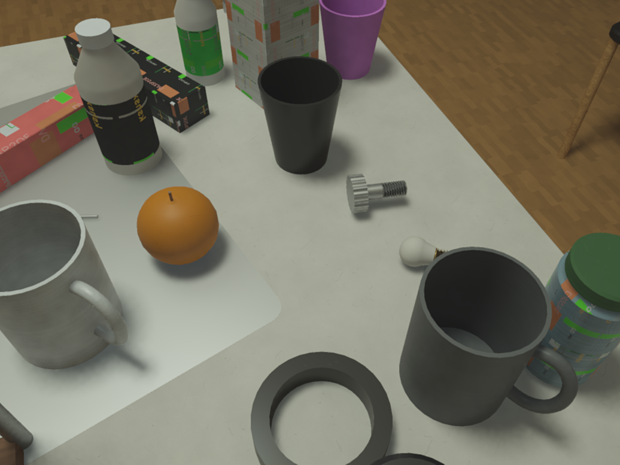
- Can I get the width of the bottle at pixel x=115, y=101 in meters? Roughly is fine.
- around 0.06 meters
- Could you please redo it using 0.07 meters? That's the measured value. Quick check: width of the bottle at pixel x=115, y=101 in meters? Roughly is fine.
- 0.07 meters
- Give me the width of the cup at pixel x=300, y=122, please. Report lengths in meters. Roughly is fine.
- around 0.08 meters
